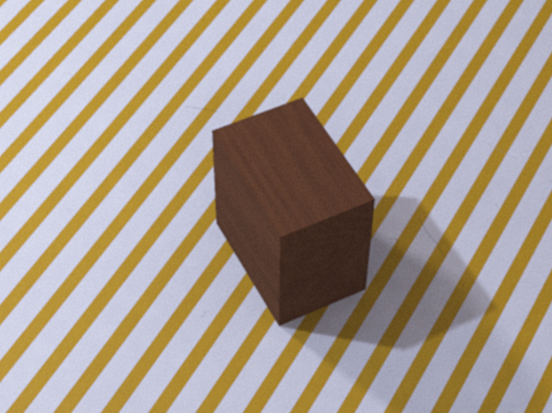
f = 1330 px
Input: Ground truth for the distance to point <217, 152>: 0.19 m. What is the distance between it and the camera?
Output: 0.19 m.
